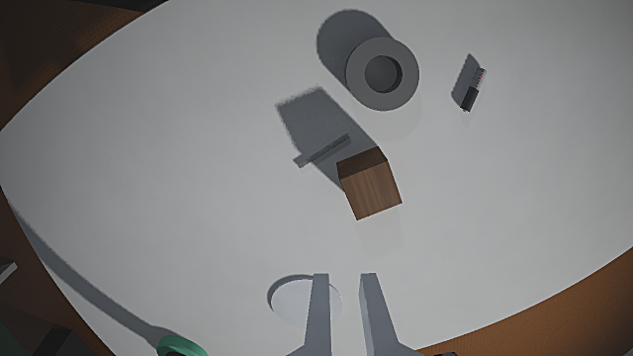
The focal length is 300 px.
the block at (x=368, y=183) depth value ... 9.5 inches
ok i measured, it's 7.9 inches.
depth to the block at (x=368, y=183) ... 7.9 inches
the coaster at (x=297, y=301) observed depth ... 11.2 inches
